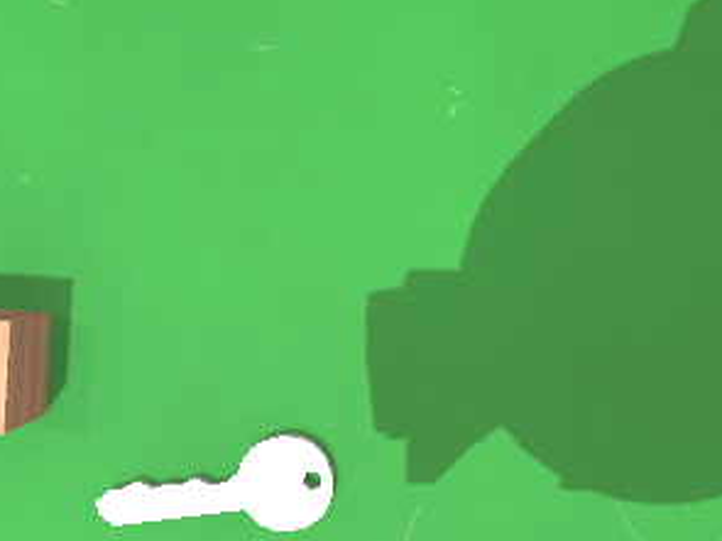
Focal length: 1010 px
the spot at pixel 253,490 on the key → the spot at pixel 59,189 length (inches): 3
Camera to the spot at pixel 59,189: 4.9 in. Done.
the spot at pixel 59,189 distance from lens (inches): 4.9
